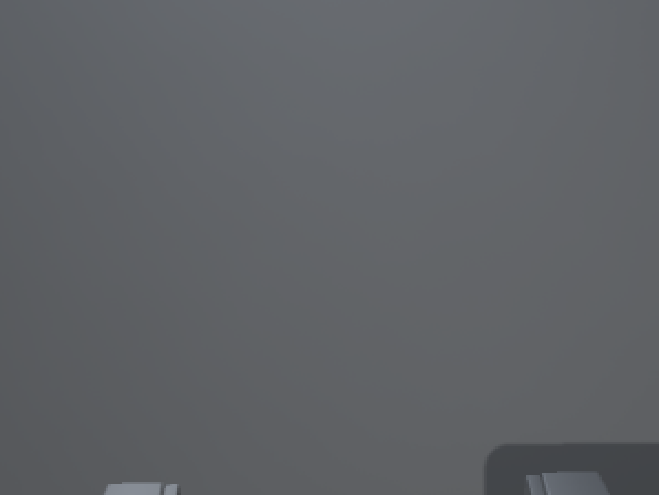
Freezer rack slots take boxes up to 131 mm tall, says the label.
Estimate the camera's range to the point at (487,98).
Around 381 mm.
